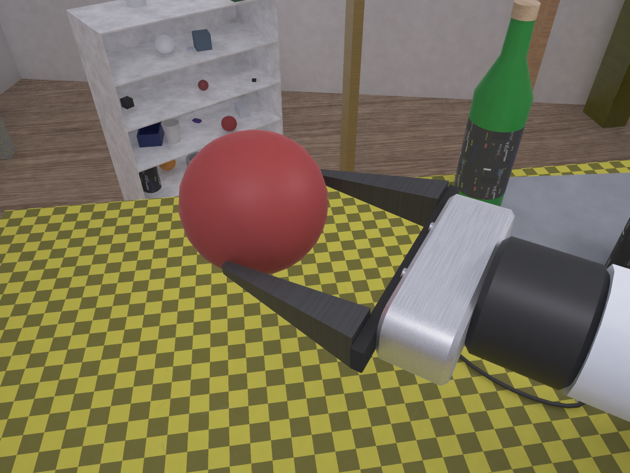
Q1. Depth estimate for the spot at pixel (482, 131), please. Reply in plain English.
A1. Seen from the camera, the spot at pixel (482, 131) lies at a depth of 67 centimeters.

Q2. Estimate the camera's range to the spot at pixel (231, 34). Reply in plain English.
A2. The spot at pixel (231, 34) sits 205 centimeters from the camera.

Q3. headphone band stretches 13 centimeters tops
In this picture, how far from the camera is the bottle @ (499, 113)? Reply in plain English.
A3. The distance from the camera to the bottle @ (499, 113) is 65 centimeters.

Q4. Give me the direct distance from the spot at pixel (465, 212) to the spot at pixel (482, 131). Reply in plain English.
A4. Between the spot at pixel (465, 212) and the spot at pixel (482, 131), the distance is 47 centimeters.

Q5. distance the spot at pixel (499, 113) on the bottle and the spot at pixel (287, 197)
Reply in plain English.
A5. From the spot at pixel (499, 113) on the bottle to the spot at pixel (287, 197) it is 50 centimeters.

